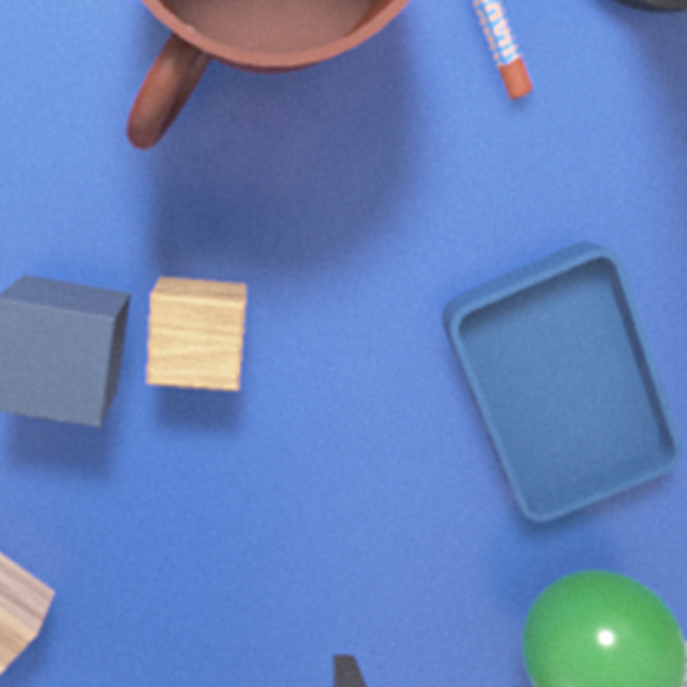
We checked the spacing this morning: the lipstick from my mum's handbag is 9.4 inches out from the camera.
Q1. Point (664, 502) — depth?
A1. 15.6 inches

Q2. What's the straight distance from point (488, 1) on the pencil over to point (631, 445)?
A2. 7.7 inches

